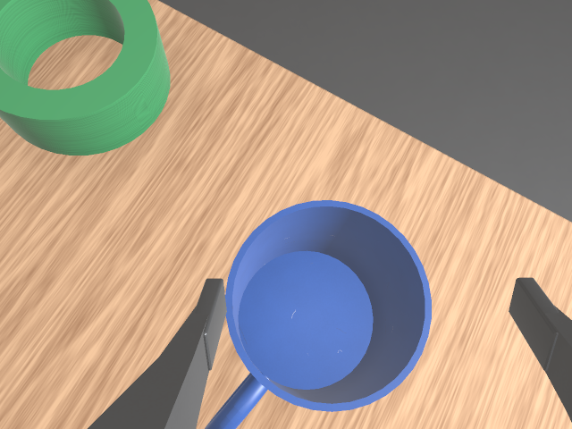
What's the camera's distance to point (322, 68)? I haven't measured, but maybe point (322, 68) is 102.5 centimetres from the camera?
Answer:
approximately 115.3 centimetres
